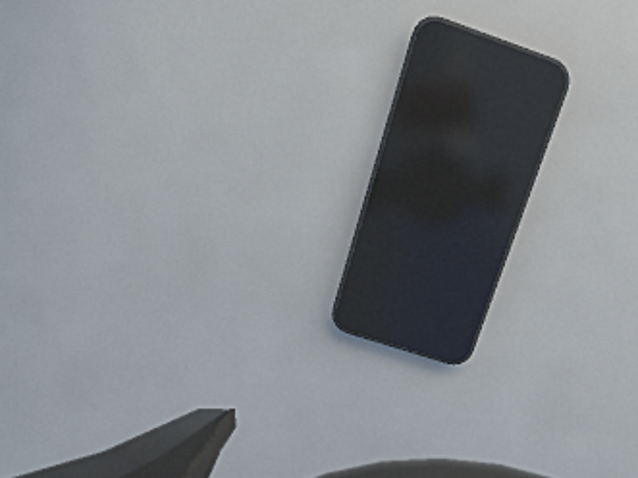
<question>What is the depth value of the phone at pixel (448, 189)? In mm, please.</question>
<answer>293</answer>
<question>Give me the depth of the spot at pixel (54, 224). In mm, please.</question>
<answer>335</answer>
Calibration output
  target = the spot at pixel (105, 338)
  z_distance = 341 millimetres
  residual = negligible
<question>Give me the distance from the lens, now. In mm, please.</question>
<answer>341</answer>
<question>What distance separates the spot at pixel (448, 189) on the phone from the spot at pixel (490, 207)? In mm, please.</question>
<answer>20</answer>
